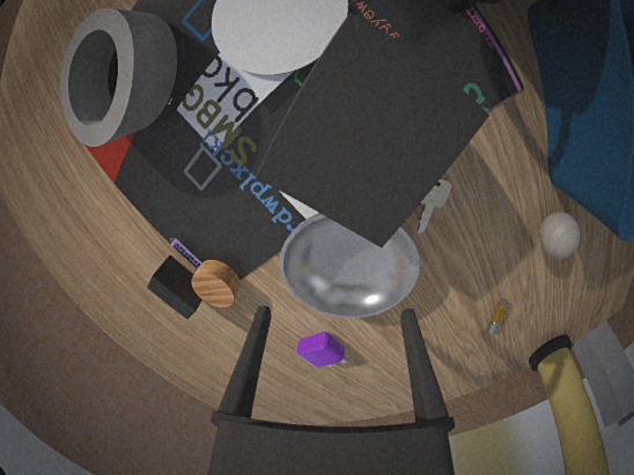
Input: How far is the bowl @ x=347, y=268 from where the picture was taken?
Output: 22 centimeters.
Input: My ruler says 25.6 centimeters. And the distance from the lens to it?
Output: 25.6 centimeters.
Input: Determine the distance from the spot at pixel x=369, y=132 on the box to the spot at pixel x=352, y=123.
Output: 0.9 centimeters.
